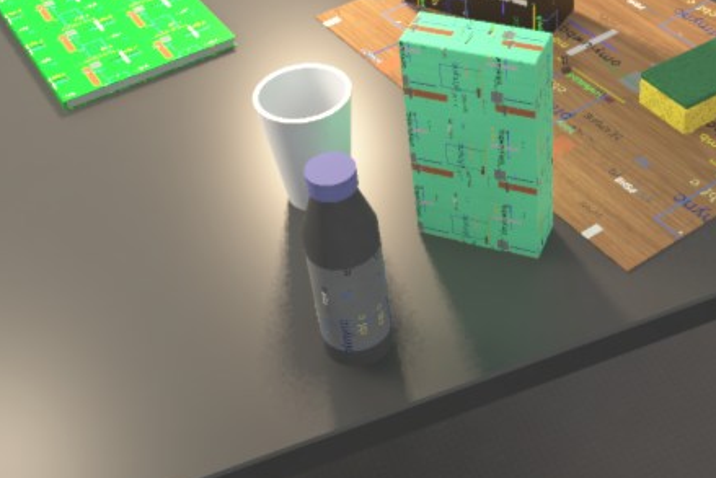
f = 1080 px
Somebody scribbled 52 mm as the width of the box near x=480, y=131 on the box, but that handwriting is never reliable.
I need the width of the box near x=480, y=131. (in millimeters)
97 mm

